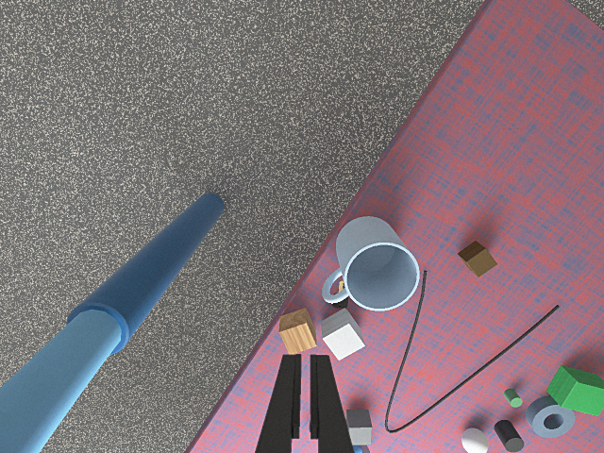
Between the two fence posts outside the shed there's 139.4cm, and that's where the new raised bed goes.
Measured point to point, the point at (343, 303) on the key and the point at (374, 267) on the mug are 7.2cm apart.
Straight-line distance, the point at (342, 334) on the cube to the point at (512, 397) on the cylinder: 30.6cm.
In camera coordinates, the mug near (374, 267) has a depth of 52.9cm.
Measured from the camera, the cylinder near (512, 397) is 58.2cm away.
